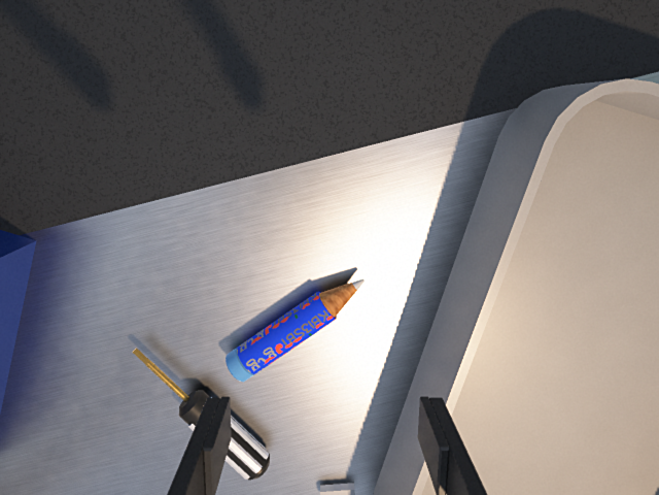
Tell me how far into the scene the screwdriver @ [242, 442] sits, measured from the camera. 11.2 inches
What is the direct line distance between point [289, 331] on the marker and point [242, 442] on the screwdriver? 2.9 inches
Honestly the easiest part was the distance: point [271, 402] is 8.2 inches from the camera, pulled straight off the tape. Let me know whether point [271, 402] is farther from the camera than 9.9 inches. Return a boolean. false
